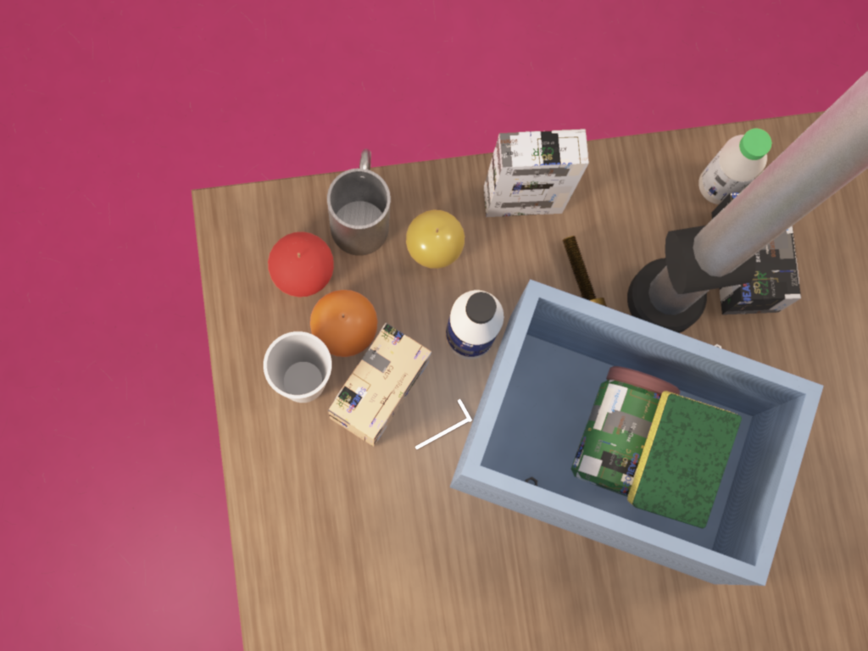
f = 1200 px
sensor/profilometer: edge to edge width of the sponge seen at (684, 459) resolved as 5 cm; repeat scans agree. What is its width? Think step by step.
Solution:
Actual size ≈ 5.0 cm (your figure)
No estimate is needed, so the answer is 5.0 cm.
